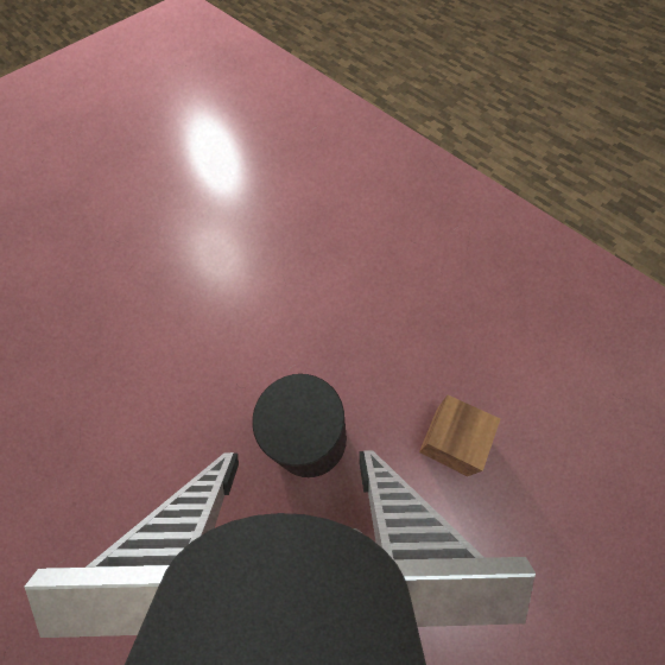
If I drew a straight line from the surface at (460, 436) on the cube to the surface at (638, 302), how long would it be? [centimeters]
15.6 centimetres
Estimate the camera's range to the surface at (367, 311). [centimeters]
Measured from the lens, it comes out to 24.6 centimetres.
24.6 centimetres
